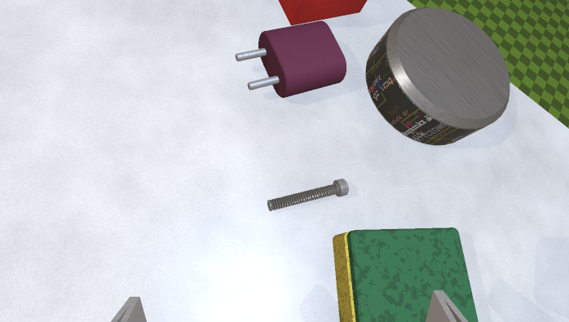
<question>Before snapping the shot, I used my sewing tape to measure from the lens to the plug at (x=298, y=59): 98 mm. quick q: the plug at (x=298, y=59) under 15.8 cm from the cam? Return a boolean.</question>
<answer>true</answer>
